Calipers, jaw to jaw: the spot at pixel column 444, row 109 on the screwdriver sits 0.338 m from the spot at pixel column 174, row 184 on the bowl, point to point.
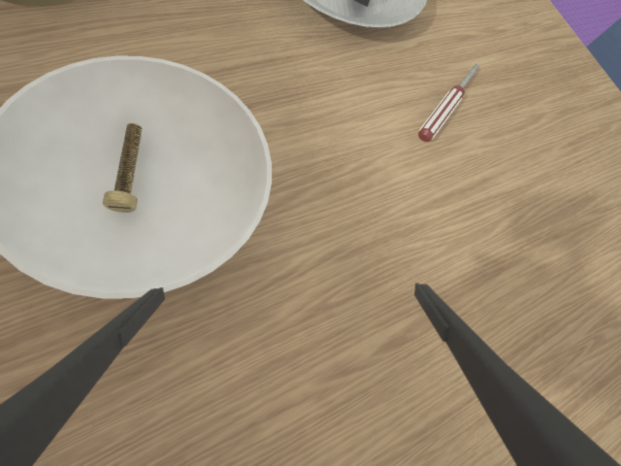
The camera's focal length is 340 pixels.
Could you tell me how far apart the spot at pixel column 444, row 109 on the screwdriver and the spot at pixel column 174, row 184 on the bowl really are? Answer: 0.338 m
